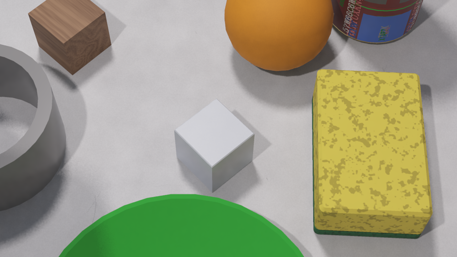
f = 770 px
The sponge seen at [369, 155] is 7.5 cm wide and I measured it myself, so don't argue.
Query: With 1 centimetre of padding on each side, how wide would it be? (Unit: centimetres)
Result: 9.5 centimetres
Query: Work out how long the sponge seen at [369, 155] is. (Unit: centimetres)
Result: about 11.4 centimetres
